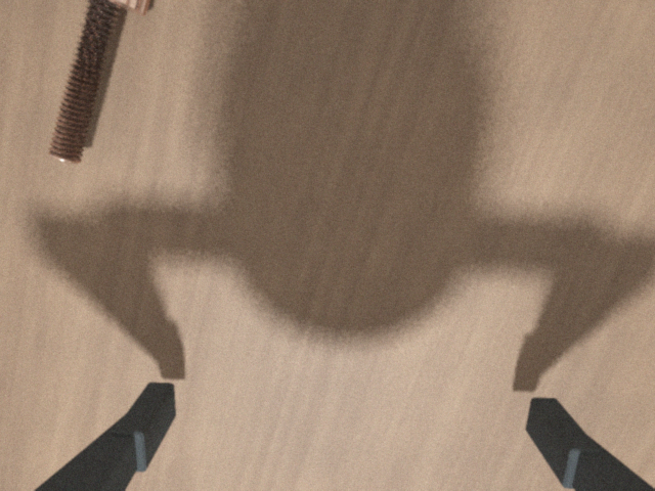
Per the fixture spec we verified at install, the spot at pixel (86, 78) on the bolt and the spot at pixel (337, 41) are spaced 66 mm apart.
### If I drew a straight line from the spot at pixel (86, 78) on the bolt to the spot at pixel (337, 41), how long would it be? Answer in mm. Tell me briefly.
No need to estimate: it's 66 mm.

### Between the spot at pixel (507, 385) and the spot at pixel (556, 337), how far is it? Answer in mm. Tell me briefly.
23 mm

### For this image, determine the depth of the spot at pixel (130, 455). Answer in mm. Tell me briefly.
It's 106 mm away.

